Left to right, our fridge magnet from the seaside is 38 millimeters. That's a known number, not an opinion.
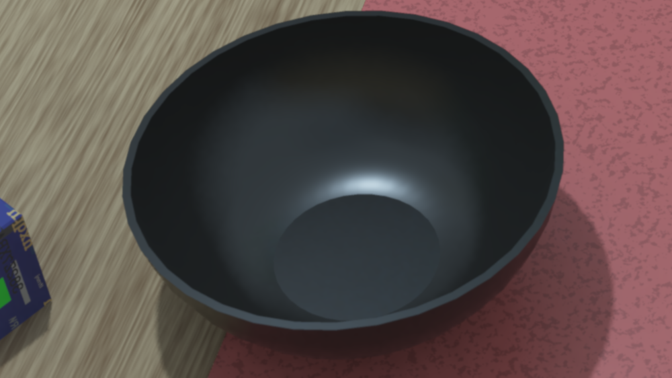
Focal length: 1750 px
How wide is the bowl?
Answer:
152 millimeters
